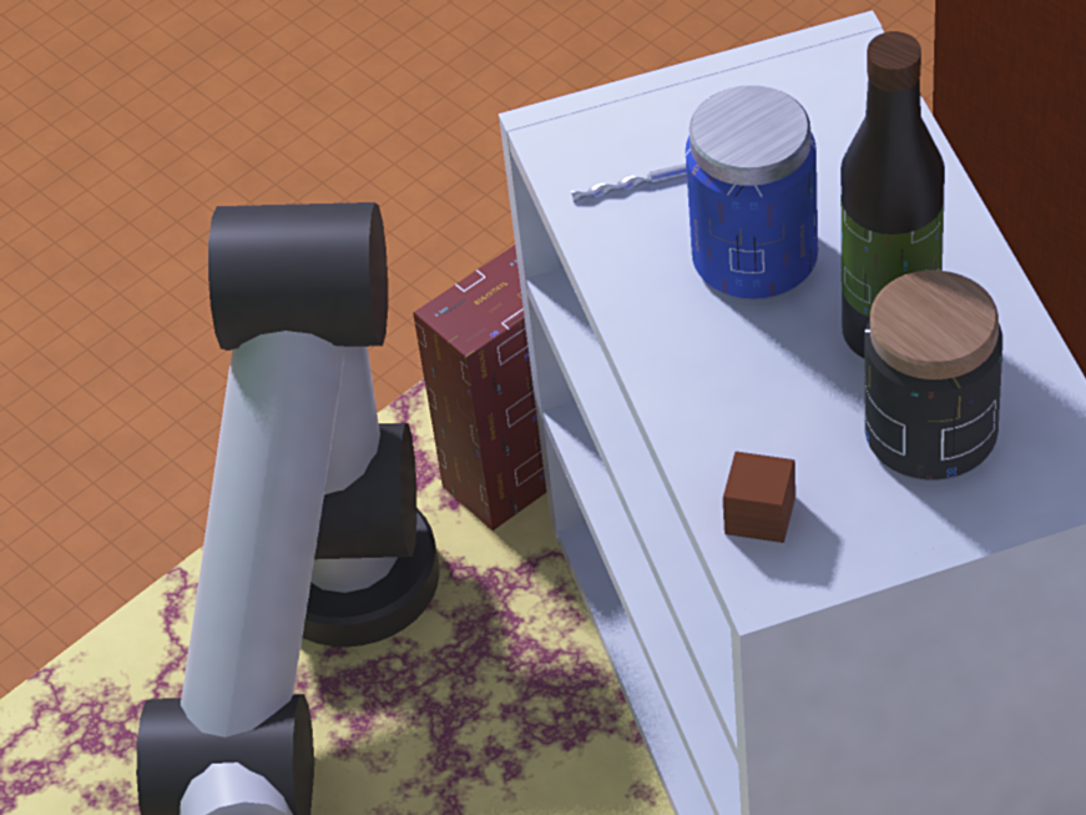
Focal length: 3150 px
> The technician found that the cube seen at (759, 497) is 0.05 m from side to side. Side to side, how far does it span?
0.05 m wide.
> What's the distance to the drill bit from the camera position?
It's 2.49 m away.
